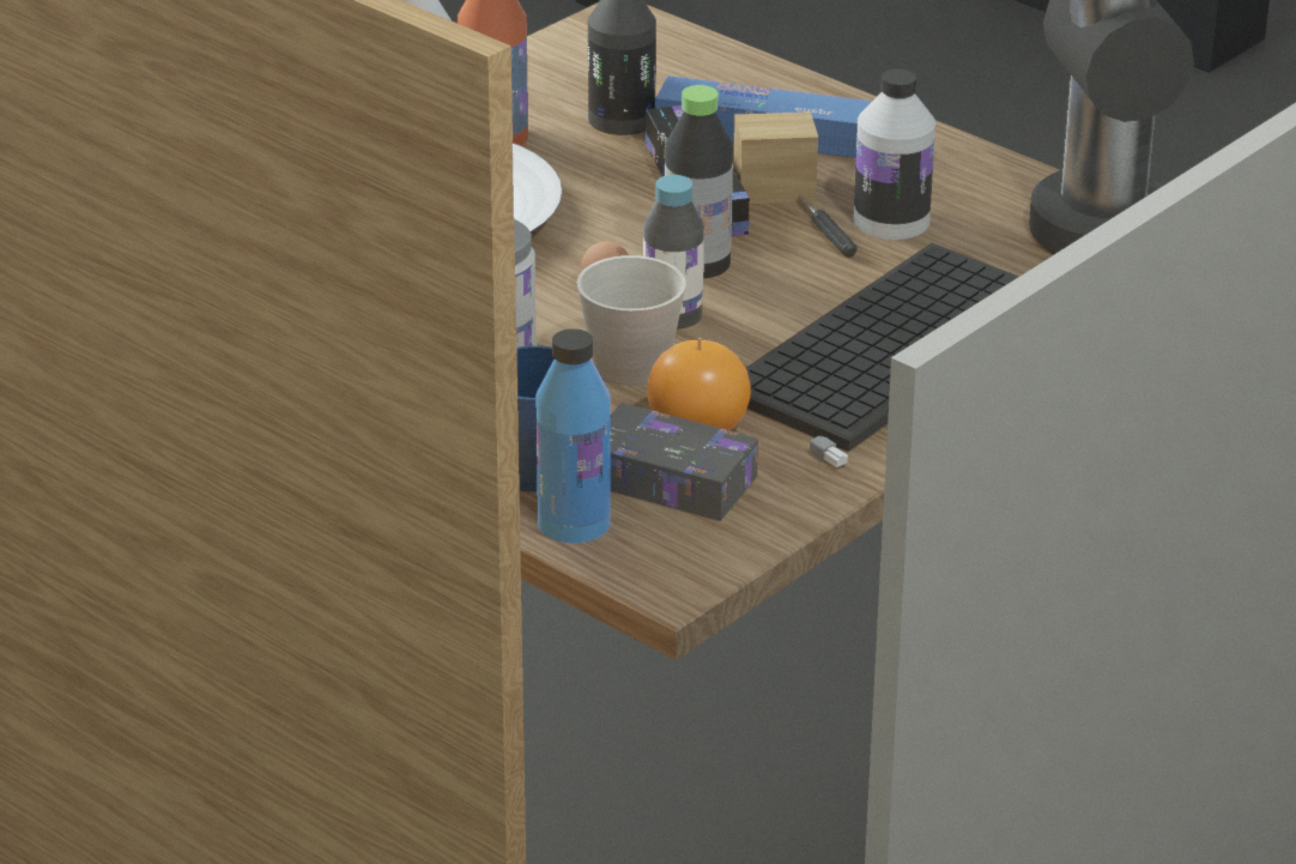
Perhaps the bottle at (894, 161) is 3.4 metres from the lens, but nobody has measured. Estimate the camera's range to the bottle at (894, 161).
About 2.93 metres from the camera.
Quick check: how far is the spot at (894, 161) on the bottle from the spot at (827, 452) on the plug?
About 0.37 metres apart.
